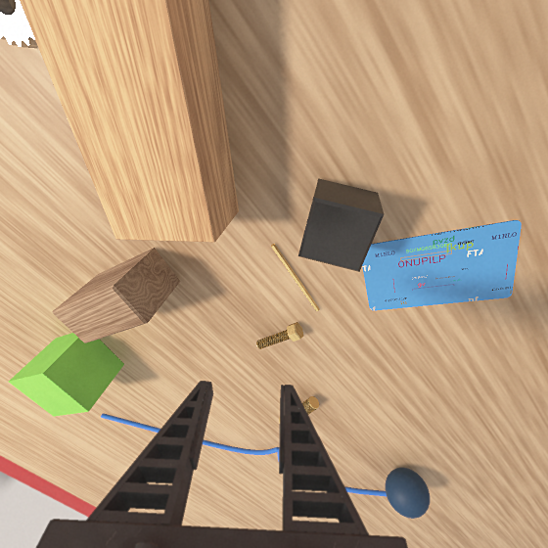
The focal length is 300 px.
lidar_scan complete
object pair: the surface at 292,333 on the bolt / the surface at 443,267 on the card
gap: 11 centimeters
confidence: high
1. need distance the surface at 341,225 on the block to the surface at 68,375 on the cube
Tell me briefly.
Straight line: 27 centimeters.
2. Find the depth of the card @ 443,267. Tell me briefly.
18 centimeters from the camera.
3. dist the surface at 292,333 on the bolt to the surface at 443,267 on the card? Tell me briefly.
According to the information above, 11 centimeters.
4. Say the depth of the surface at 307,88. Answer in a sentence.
It's 14 centimeters away.
